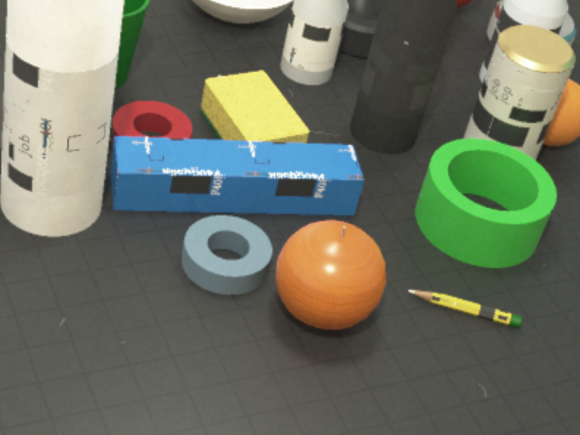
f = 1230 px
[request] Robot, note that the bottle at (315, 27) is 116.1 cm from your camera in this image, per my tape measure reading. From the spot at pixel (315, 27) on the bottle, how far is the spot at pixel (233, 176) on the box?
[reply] 21.7 cm.
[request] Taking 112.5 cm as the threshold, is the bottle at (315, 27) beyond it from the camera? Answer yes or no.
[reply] Yes.
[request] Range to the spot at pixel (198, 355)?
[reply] 91.8 cm.
